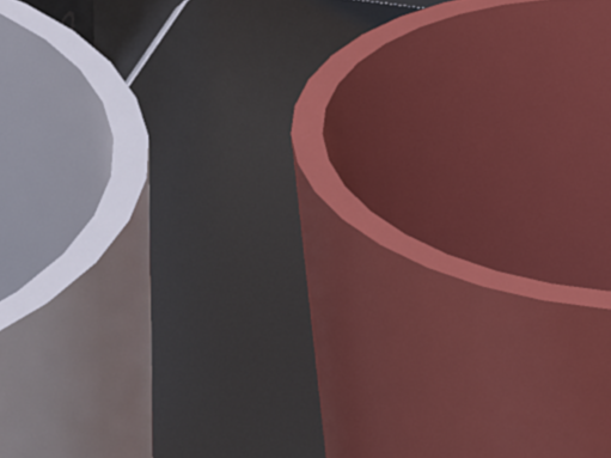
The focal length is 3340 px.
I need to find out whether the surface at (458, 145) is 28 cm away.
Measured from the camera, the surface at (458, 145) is 34.9 cm away.
